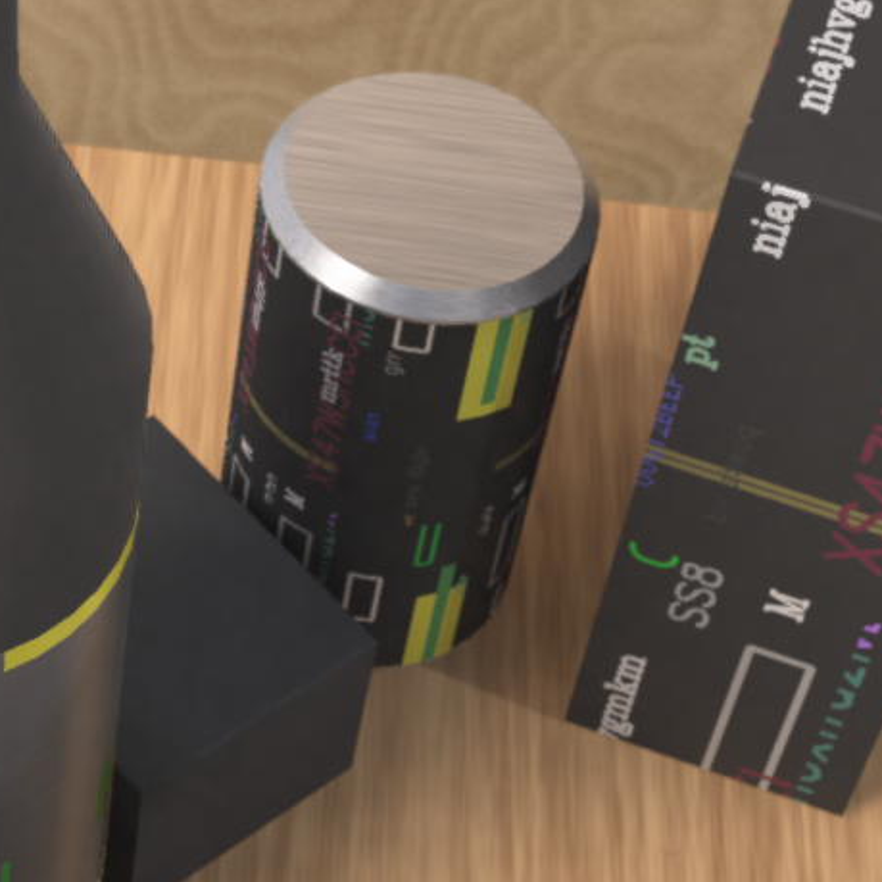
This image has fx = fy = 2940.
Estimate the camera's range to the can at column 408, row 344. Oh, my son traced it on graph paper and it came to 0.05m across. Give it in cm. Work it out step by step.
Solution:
True span = 5.0 cm (given)
Edge pixels: (241, 329), (552, 407)
Span in pixels = √((552 - 241)² + (407 - 329)²) = 321 px
Depth = focal length × true span / span in pixels = 2940 × 5.0 / 321 = 45.8 cm
